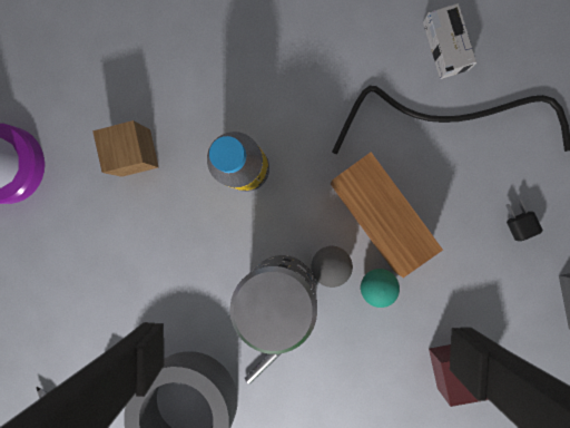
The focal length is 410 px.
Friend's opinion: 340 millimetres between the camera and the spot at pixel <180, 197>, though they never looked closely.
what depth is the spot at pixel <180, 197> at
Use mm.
Along the camera's viewing axis, the spot at pixel <180, 197> is 463 millimetres out.
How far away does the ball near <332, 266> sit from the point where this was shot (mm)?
Seen from the camera, the ball near <332, 266> lies at a depth of 409 millimetres.
